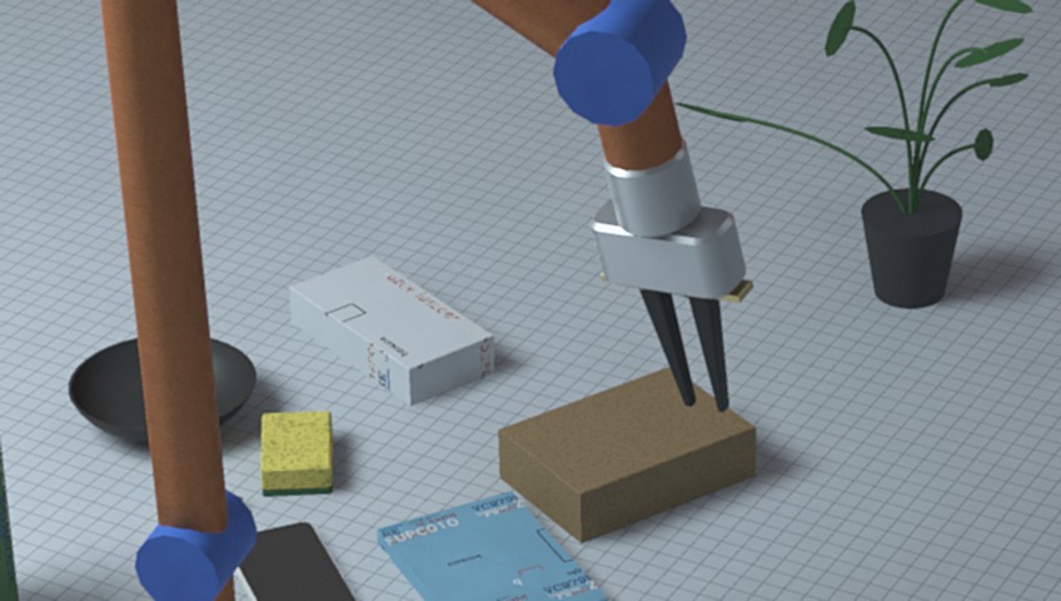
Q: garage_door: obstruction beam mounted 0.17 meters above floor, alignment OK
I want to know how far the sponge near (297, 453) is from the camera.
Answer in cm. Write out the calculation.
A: True span ≈ 5.7 cm
Edge pixels: (262, 453), (332, 453)
Span in the image = 332 − 262 = 70 px
Focal length ≈ 3670 px
Distance = focal length × true span ÷ span in the image = 3670 × 5.7 ÷ 70 = 298.8 cm
